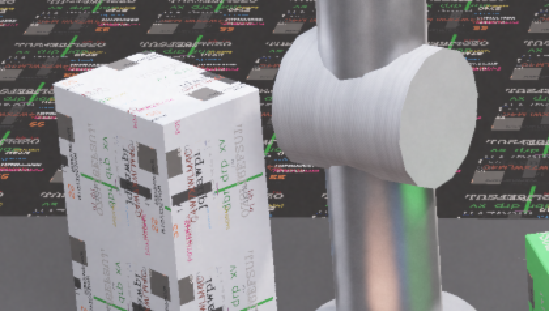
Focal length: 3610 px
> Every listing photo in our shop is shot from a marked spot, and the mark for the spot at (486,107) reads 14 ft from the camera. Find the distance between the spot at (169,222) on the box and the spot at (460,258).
About 0.9 ft.
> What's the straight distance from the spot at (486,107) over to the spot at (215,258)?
About 7.4 ft.
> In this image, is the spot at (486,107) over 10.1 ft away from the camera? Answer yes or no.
Yes.
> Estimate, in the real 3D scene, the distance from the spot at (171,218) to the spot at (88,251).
About 0.3 ft.
